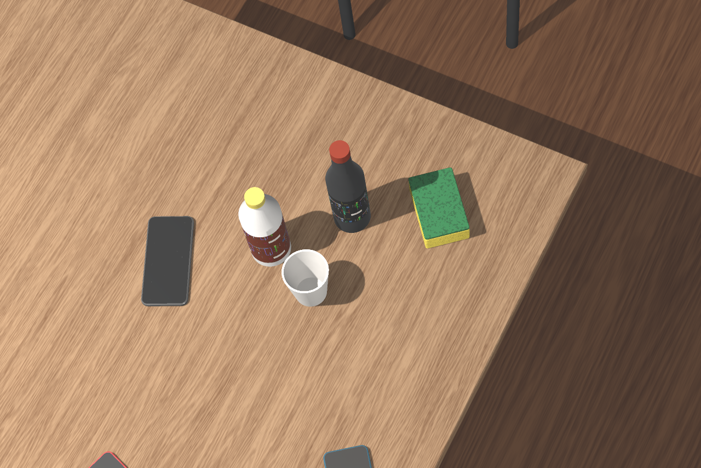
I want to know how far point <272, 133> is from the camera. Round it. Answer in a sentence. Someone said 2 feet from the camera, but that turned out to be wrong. The scene depth at point <272, 133> is 8 feet.
